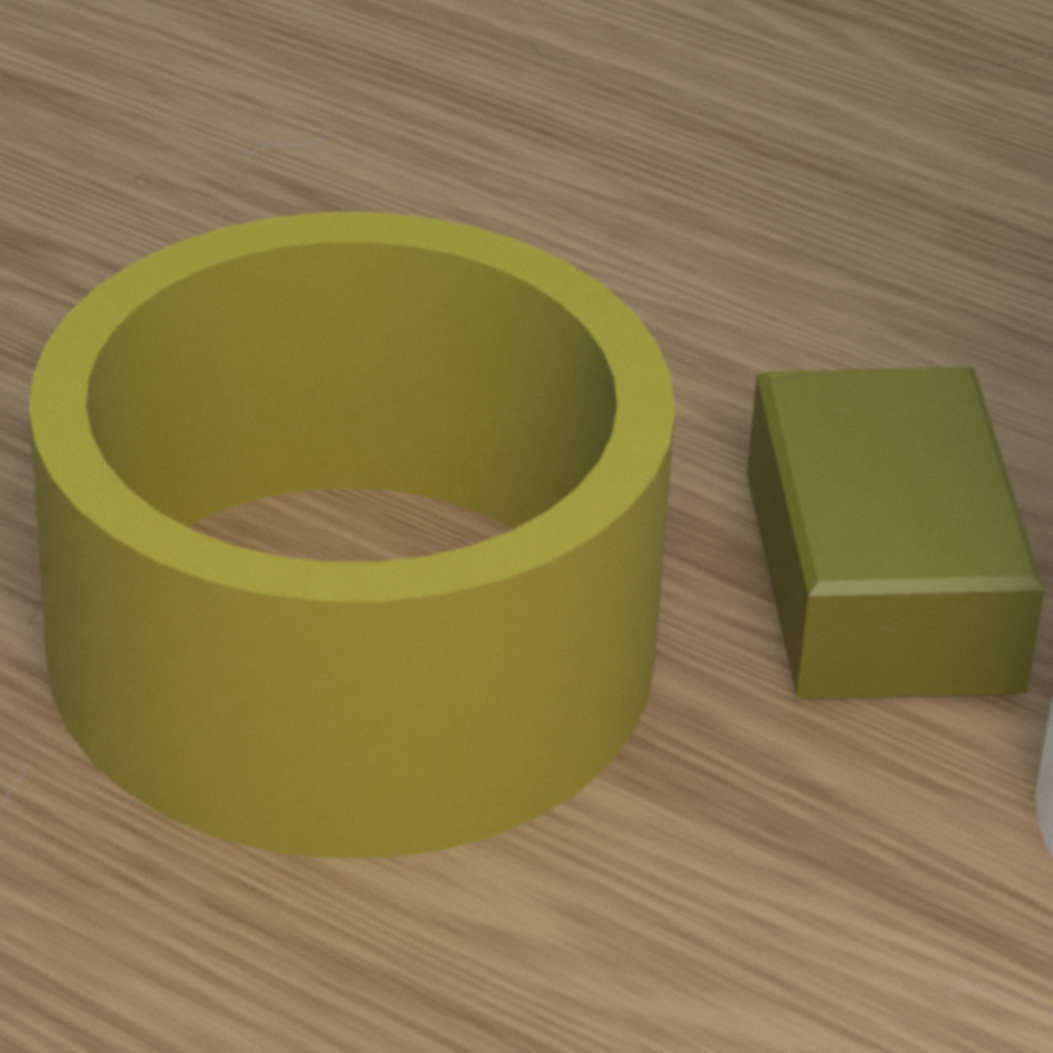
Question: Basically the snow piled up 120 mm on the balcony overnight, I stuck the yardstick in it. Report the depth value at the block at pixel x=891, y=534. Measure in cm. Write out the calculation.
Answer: True size ≈ 4.1 cm
Edges: (761, 536), (1024, 529)
Size in the image = √((1024 − 761)² + (536 − 529)²) = 263 px
Focal length ≈ 3440 px
Depth = focal length × true size ÷ size in the image = 3440 × 4.1 ÷ 263 = 53.6 cm
